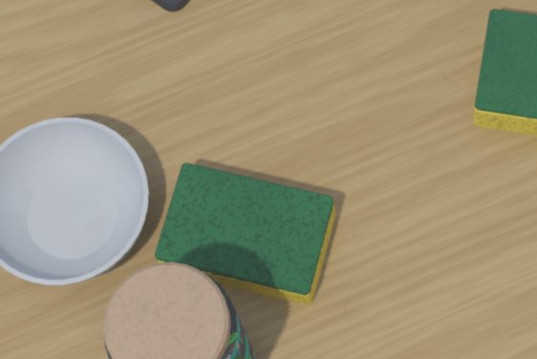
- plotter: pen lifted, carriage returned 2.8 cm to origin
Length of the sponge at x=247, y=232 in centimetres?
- 10.2 cm
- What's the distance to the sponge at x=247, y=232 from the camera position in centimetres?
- 97.2 cm
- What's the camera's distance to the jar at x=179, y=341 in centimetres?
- 84.5 cm
